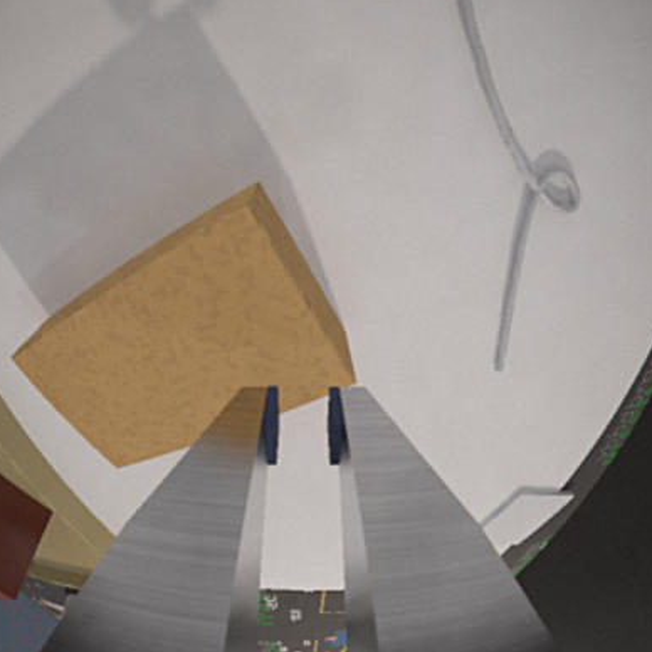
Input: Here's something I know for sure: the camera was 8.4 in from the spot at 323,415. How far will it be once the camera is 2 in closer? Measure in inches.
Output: 6.4
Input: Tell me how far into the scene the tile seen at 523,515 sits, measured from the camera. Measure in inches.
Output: 12
